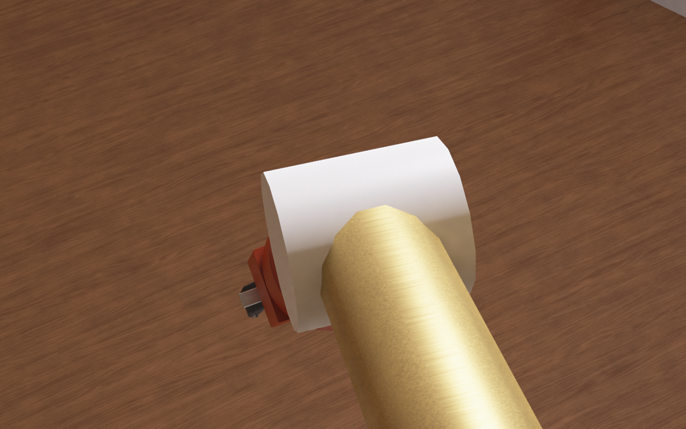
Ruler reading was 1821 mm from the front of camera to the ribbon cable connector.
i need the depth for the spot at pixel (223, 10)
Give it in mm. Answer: around 2627 mm
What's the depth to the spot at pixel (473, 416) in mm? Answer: around 355 mm
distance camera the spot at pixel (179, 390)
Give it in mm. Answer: around 1992 mm
